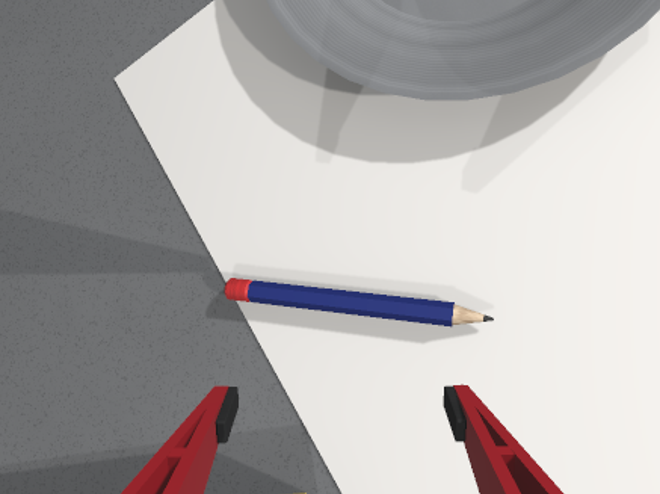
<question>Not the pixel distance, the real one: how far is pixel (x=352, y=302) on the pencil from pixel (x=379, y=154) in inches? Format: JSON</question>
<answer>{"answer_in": 2.5}</answer>
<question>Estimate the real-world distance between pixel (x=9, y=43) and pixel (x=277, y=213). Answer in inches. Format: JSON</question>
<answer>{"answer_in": 7.4}</answer>
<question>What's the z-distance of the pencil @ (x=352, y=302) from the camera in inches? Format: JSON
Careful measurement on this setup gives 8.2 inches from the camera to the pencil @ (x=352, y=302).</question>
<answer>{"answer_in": 8.2}</answer>
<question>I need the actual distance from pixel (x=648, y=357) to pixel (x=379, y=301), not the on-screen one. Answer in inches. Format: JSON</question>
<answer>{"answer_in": 3.9}</answer>
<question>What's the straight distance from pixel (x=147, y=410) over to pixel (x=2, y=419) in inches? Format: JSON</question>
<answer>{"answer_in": 3.1}</answer>
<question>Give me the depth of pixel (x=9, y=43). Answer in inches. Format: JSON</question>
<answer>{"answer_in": 11.3}</answer>
